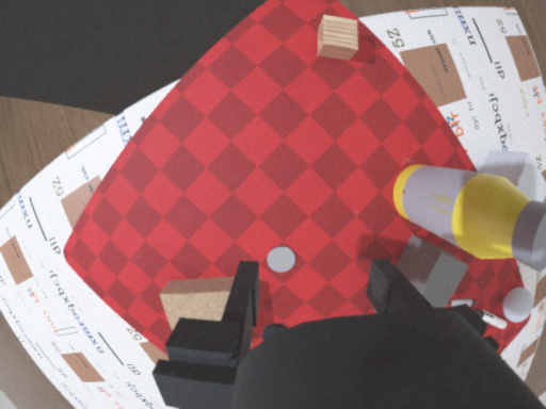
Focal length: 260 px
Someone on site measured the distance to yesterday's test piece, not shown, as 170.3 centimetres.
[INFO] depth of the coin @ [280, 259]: 19.7 centimetres
